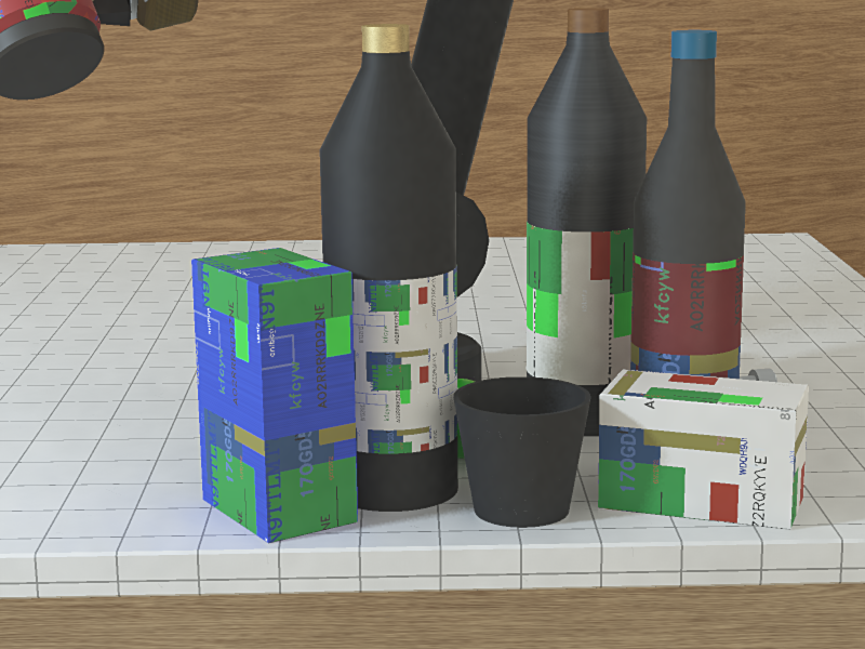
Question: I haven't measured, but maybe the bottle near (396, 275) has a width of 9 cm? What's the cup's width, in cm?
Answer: 7.3 centimeters

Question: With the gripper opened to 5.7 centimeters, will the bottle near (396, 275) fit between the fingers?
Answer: no

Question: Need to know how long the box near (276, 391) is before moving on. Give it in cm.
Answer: 18.8 centimeters

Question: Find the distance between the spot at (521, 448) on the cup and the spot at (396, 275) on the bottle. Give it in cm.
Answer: 13.4 centimeters

